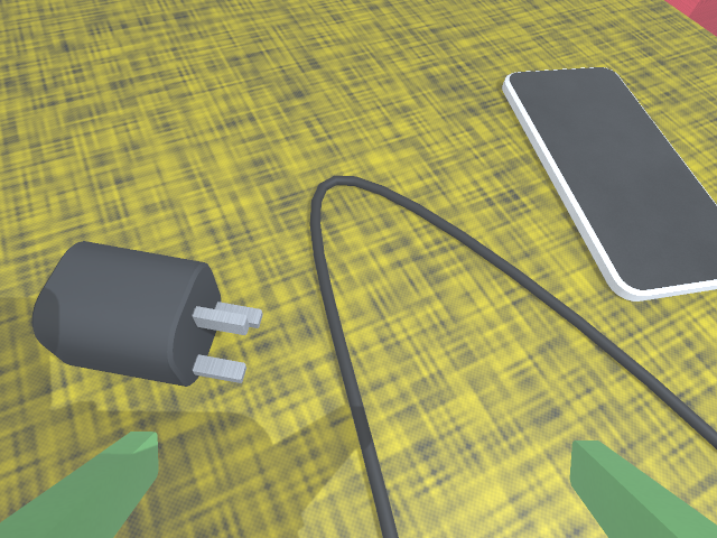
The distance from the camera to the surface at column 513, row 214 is 23.4 cm.
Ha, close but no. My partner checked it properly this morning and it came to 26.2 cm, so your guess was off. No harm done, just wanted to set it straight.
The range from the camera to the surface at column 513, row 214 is 26.2 cm.
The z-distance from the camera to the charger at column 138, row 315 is 16.3 cm.
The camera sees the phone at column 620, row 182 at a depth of 26.9 cm.
